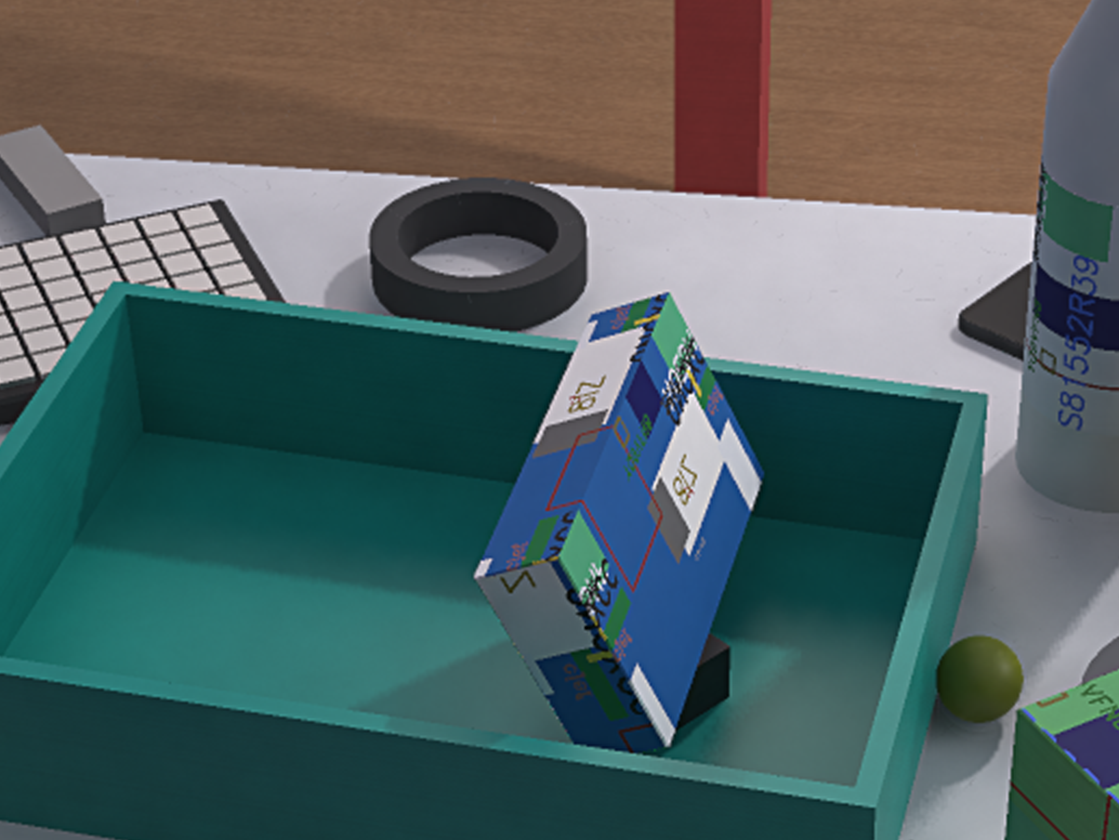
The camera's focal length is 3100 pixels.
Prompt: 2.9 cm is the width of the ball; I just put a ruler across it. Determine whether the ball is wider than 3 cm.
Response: No.

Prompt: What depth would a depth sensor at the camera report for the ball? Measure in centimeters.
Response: 103.9 cm.

